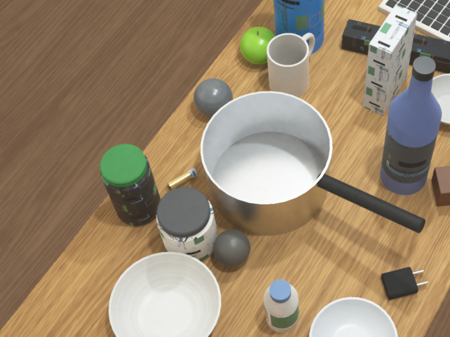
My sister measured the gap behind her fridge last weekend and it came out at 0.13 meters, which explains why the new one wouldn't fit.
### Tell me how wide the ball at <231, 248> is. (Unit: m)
0.05 meters

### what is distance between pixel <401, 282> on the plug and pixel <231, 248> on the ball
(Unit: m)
0.26 meters

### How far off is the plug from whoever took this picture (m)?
1.27 meters

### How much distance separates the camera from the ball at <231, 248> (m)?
1.27 meters

